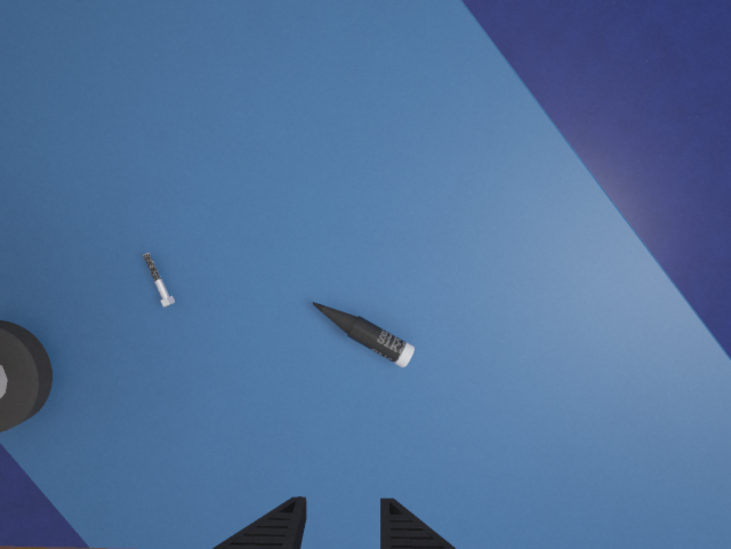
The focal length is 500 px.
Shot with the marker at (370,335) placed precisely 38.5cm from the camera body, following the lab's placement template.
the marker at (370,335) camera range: 38.5cm
